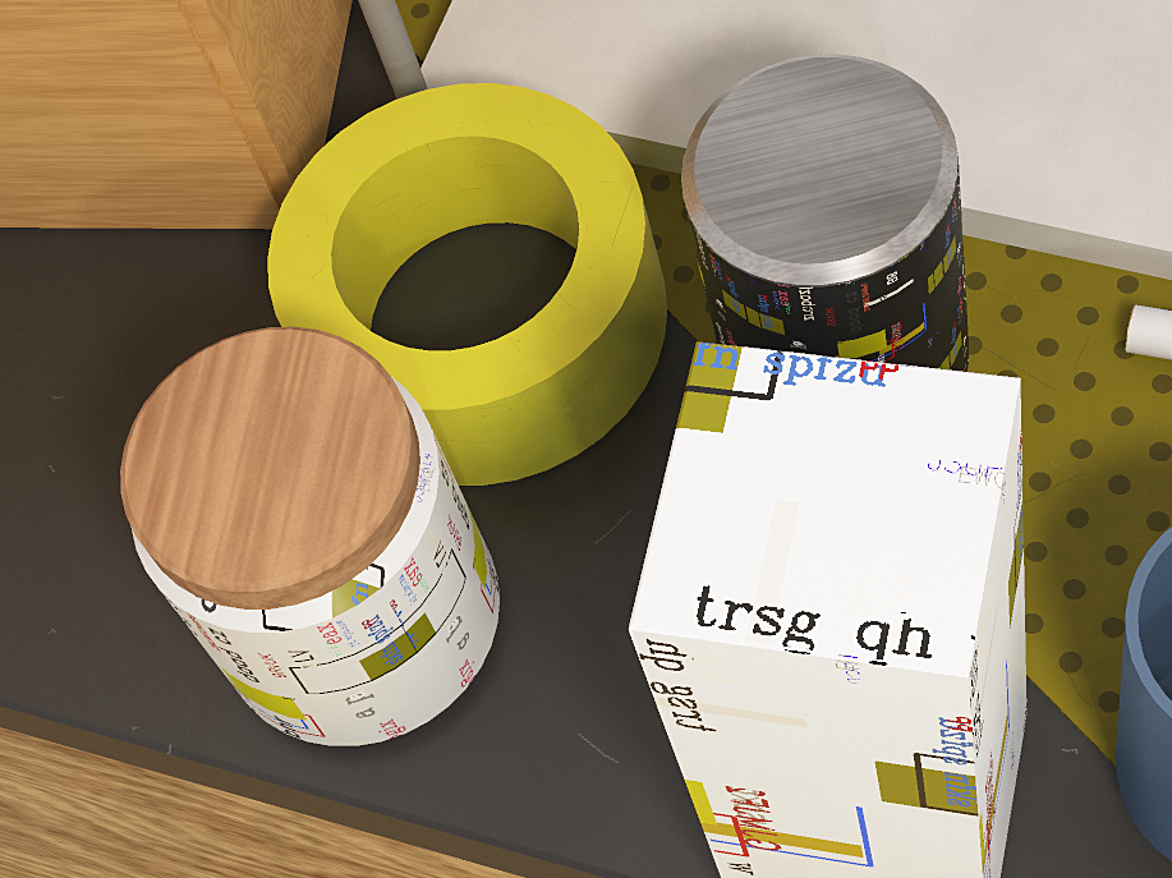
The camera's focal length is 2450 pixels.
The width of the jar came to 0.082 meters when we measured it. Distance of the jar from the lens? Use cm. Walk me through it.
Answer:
Physical size ~ 8.2 cm (your figure)
Edges: (190, 628), (437, 442)
Apparent size = sqrt((437 - 190)**2 + (628 - 442)**2) = 309 px
Distance from the camera = focal length * physical size / apparent size = 2450 * 8.2 / 309 = 65.0 cm
